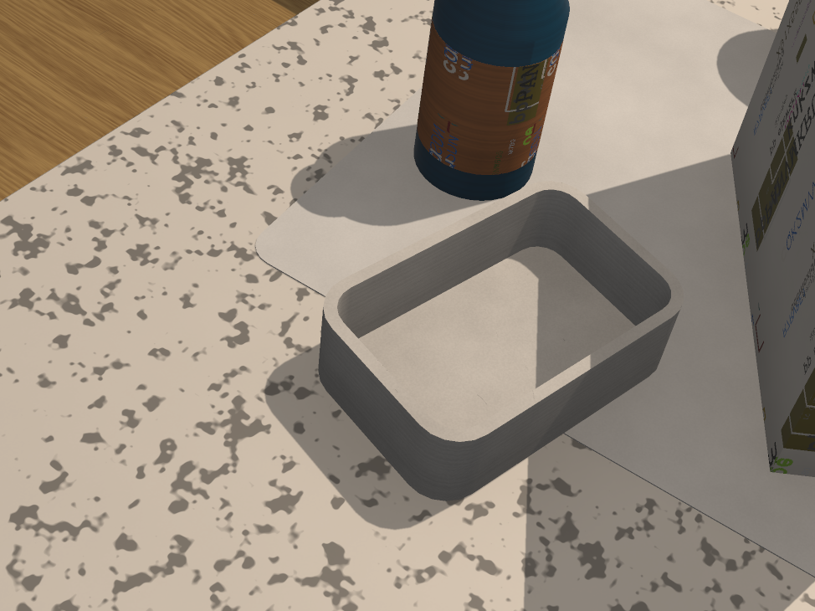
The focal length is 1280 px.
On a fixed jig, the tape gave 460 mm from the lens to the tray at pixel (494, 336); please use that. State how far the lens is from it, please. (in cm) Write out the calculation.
Depth = 46.0 cm (given)
Answer: 46.0 cm
